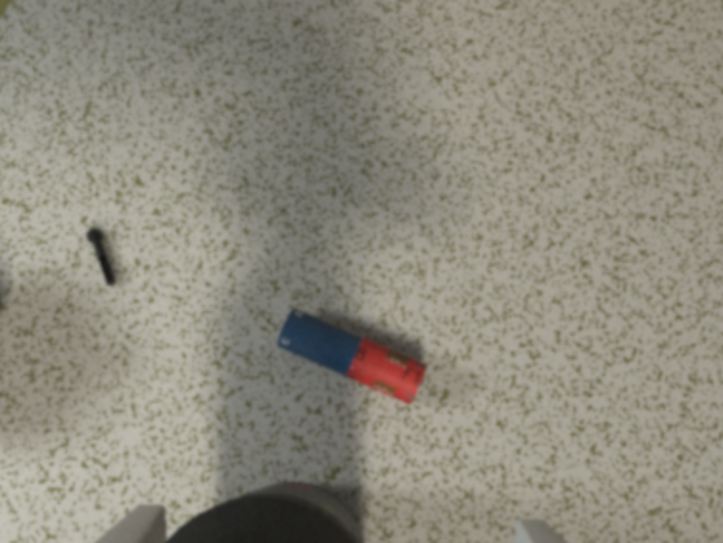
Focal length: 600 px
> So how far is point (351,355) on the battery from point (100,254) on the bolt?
approximately 14 cm
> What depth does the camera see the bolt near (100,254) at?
approximately 30 cm
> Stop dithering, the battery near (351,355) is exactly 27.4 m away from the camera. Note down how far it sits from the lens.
27.4 m can't be right. It looks like about 27.4 cm.
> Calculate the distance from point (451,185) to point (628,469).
approximately 16.6 cm
